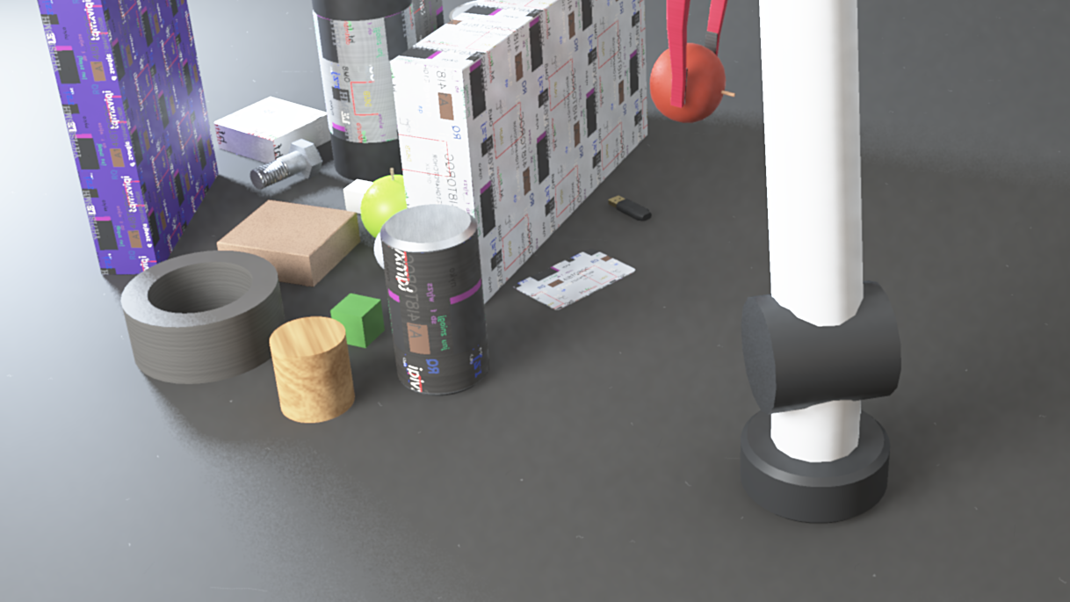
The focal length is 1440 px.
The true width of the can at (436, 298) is 6.4 centimetres.
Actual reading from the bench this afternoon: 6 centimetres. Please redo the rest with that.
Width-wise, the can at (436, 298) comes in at 6 centimetres.
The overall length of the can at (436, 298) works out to 12.5 centimetres.
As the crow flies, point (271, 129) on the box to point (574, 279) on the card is 36.4 centimetres.
